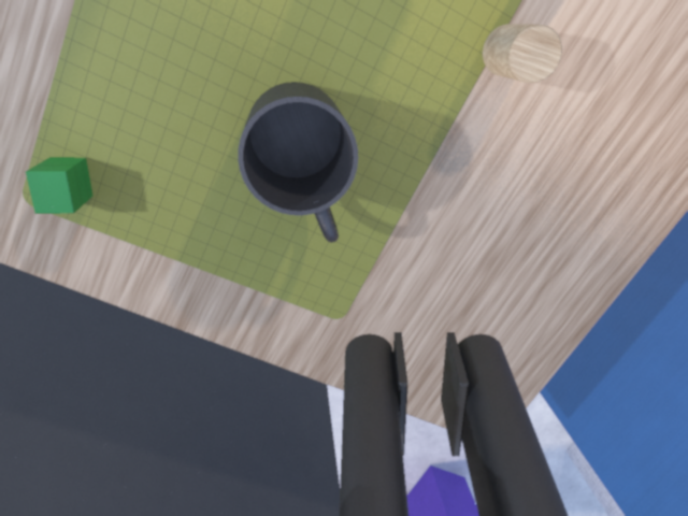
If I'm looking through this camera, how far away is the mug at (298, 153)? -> 39.6 centimeters.
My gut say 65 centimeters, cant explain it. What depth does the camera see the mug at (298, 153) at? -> 39.6 centimeters.
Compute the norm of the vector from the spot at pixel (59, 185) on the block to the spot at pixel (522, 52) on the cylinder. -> 32 centimeters.
